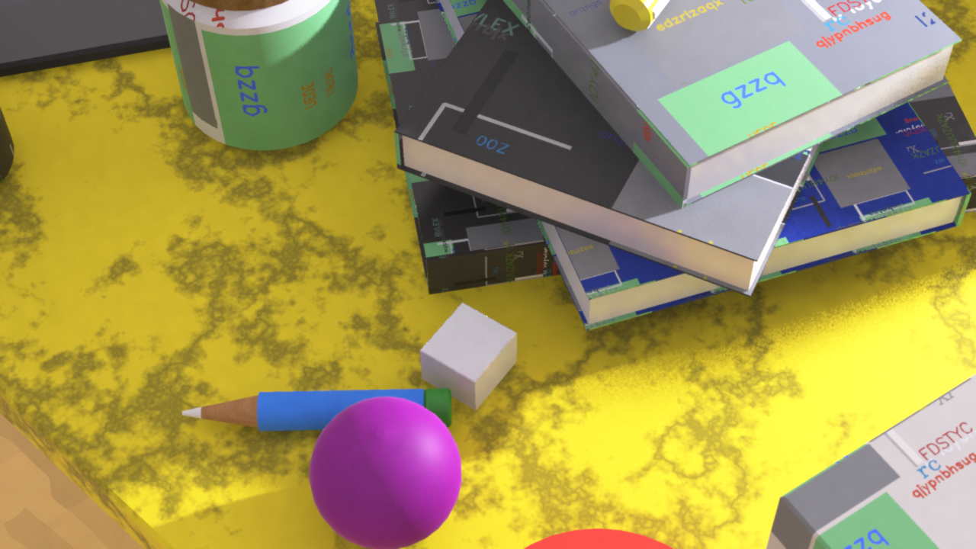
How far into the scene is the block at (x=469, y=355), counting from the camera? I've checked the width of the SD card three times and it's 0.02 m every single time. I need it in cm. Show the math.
Physical span ≈ 3.4 cm
Opposite edges: (433, 335), (504, 376)
Span in the image = sqrt((504 - 433)^2 + (376 - 335)^2) = 82 px
Focal length ≈ 1570 px
Distance from the camera = focal length * physical span / span in the image = 1570 * 3.4 / 82 = 65.1 cm
